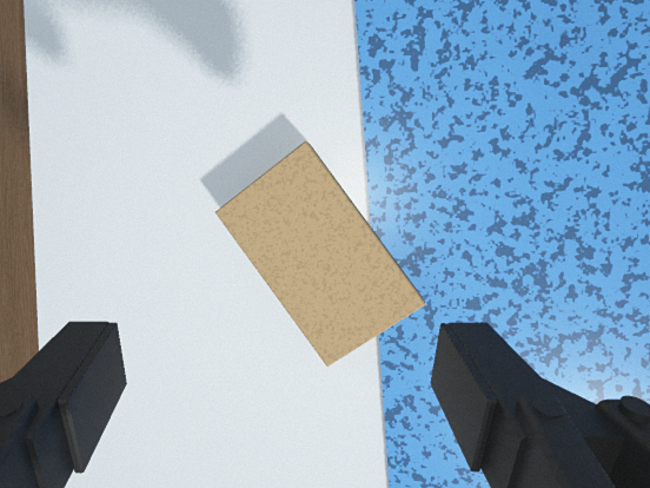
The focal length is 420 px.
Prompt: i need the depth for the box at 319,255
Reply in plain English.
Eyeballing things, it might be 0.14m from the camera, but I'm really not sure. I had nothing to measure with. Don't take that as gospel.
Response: Relative to the camera, the box at 319,255 sits at a depth of 0.215m.

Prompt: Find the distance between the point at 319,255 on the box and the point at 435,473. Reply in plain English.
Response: The vector from the point at 319,255 on the box to the point at 435,473 has a length of 0.142m.

